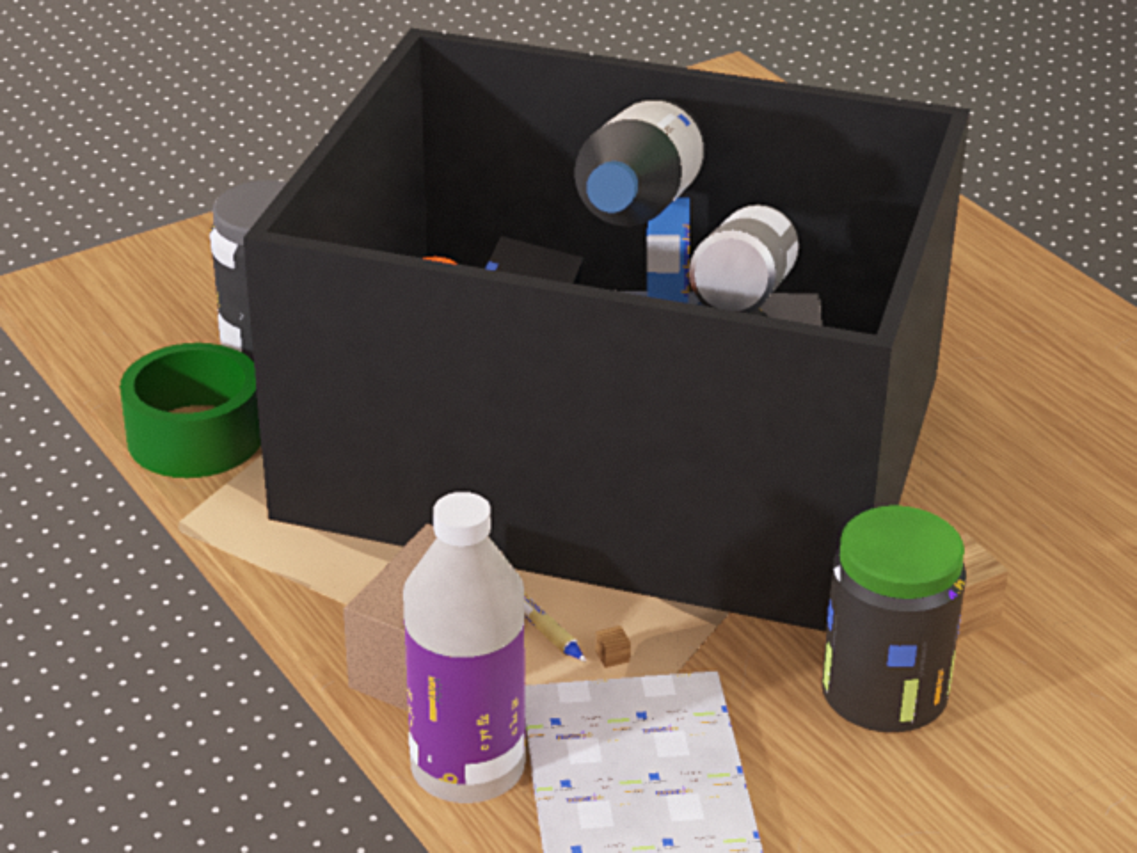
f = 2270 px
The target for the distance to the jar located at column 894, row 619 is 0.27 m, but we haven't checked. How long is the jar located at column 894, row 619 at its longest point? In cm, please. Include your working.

Depth ≈ 134.1 cm
Edges: (883, 732), (906, 507)
Size in pixels = √((906 − 883)² + (732 − 507)²) = 226 px
Real size = depth × size in pixels ÷ focal length = 134.1 × 226 ÷ 2270 = 13.4 cm
